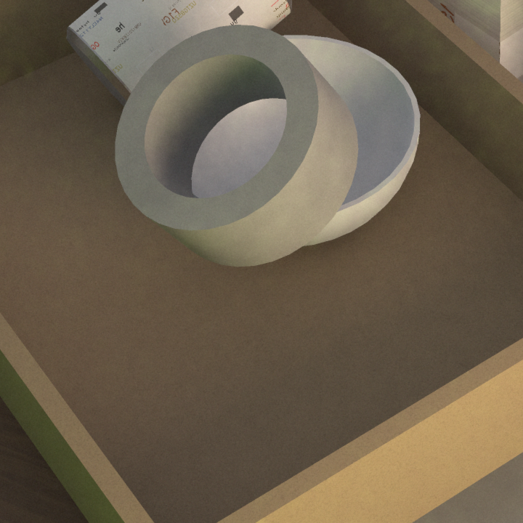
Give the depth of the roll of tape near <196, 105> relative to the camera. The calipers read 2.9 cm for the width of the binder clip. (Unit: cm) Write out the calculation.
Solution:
Actual size ≈ 11.9 cm
Edges: (153, 63), (320, 231)
Apparent size = √((320 - 153)² + (231 - 63)²) = 237 px
Focal length ≈ 1640 px
Depth = focal length · actual size / apparent size = 1640 · 11.9 / 237 = 82.3 cm
